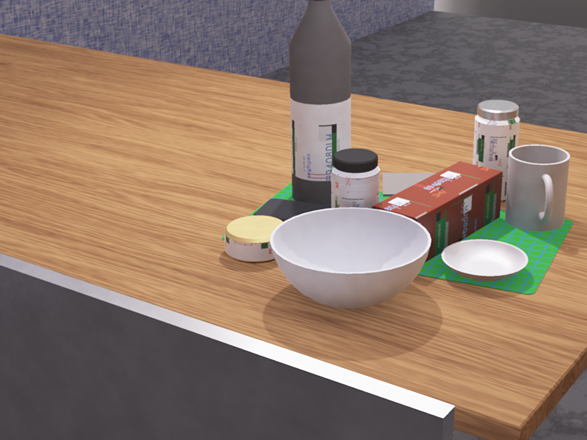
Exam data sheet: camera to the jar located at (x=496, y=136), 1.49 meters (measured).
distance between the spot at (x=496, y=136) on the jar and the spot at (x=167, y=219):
0.48 meters
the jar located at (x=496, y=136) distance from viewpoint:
1.49 meters
